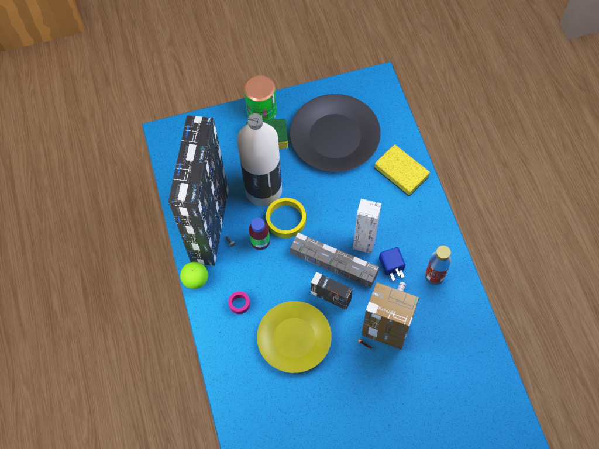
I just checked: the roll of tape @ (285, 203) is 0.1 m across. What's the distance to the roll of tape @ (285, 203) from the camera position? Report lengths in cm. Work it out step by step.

Real span = 10.0 cm (given)
Edges: (266, 217), (305, 217)
Span in the image = 305 - 266 = 39 px
Focal length ≈ 810 px
Distance = focal length · real span / span in the image = 810 · 10.0 / 39 = 207.7 cm
